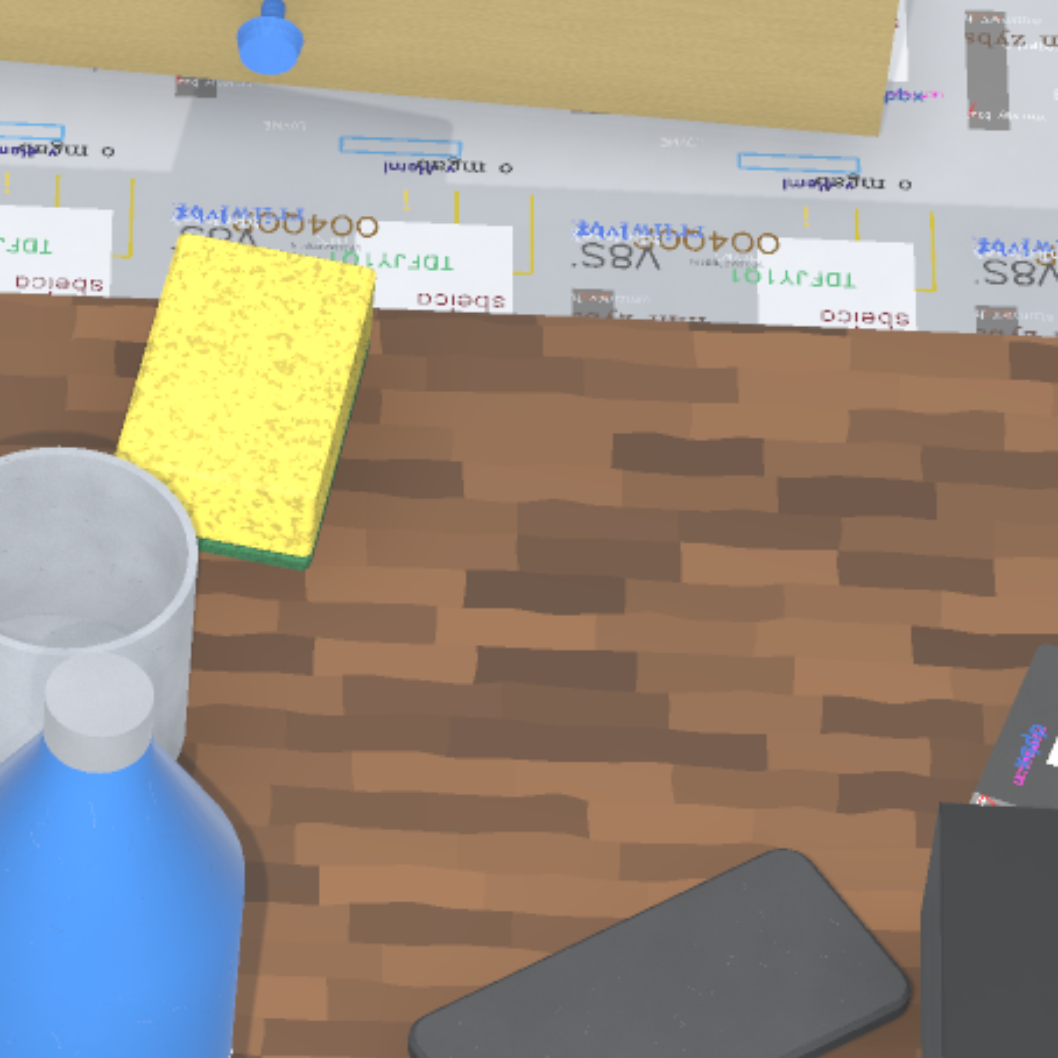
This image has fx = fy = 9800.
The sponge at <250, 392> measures 0.07 m across.
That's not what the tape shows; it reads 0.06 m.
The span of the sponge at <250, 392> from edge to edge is 0.06 m.
